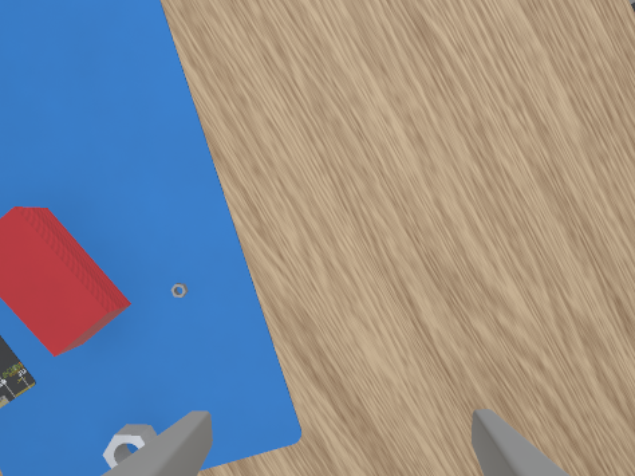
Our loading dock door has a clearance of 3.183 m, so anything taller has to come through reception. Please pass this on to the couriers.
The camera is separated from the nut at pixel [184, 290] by 0.322 m.
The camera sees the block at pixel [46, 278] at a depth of 0.305 m.
